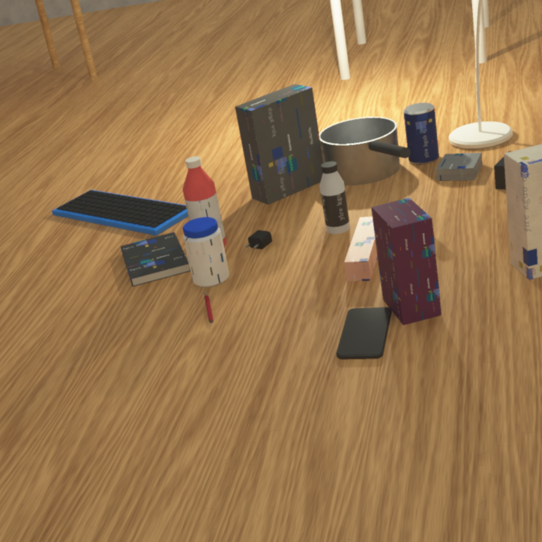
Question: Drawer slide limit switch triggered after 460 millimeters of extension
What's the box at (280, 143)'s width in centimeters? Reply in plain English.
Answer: 17 cm, roughly.

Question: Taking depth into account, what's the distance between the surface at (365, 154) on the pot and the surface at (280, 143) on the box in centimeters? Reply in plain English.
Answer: 18 cm

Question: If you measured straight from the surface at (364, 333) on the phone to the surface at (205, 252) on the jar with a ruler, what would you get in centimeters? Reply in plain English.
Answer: About 37 cm.

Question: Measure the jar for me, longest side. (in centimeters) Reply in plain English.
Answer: It measures roughly 13 cm.

